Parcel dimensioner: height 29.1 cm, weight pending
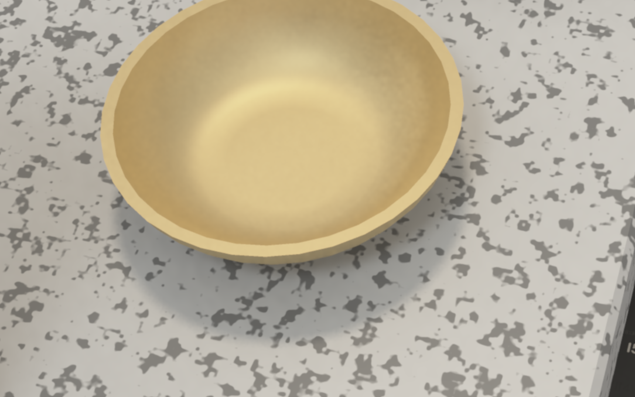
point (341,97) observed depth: 38.8 cm.
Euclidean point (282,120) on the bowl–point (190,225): 4.1 cm.
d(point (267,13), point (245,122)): 2.9 cm.
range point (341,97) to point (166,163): 4.7 cm.
